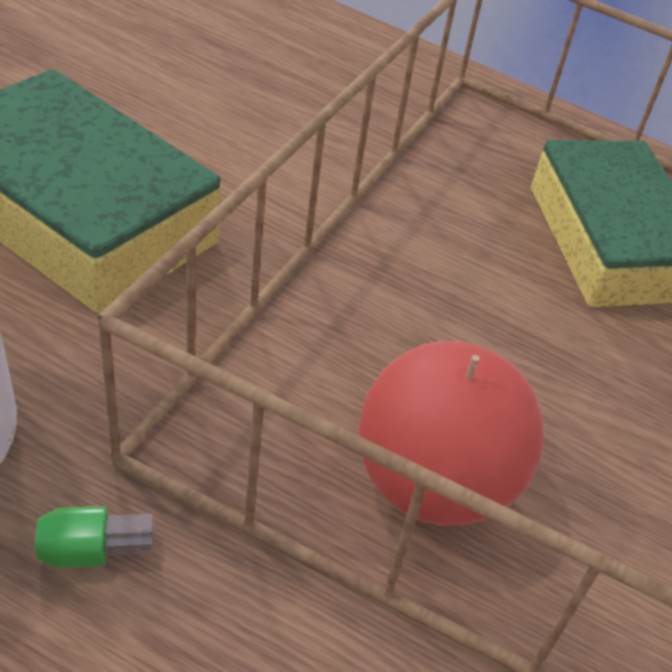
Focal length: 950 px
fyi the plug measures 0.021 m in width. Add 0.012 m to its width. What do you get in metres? 0.033 m
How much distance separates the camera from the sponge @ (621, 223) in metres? 0.502 m
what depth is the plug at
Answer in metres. 0.343 m
